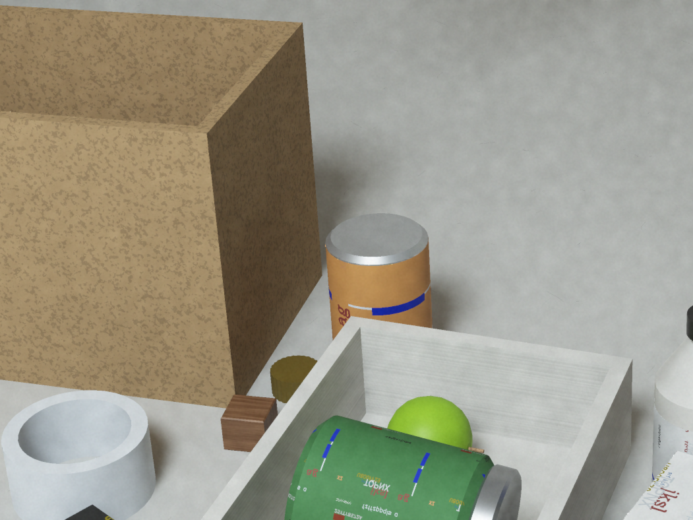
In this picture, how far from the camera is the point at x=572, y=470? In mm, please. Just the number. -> 1063
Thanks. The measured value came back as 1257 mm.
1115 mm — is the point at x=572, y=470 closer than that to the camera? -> no
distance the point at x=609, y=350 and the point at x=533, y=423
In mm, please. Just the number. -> 160
